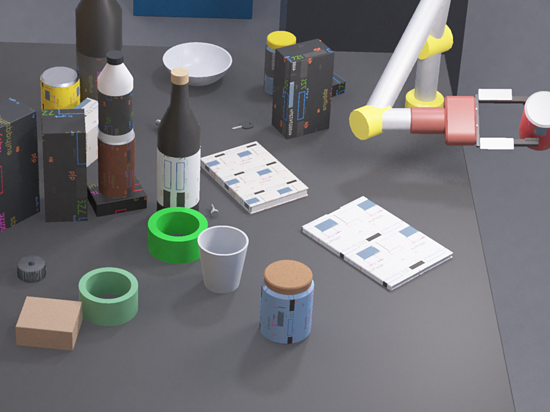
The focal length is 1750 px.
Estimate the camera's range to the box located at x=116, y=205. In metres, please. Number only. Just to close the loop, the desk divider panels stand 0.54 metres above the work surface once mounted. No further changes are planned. 3.15
